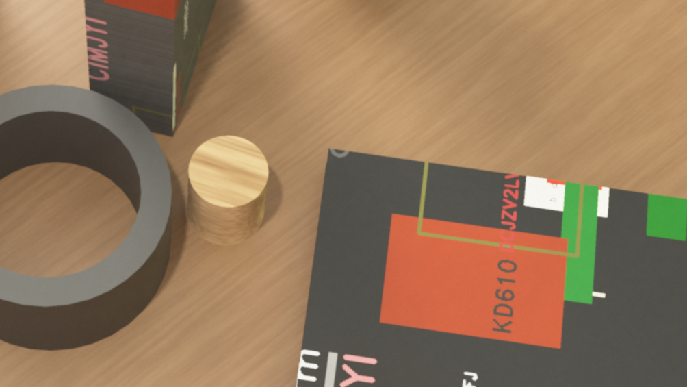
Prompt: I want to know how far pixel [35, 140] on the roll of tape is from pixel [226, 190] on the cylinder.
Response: Somewhere around 8.9 cm.

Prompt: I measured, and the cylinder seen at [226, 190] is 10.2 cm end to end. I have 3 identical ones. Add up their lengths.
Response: It works out to 30.6 cm.

